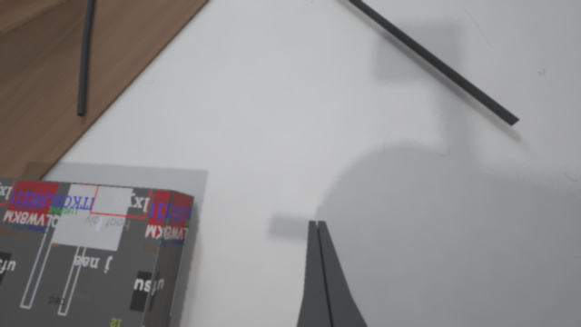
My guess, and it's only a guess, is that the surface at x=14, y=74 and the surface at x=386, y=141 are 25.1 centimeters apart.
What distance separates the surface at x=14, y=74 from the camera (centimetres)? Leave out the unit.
18.9

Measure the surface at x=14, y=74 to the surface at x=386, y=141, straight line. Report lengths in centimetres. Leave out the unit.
26.6

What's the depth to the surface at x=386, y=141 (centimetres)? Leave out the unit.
13.4

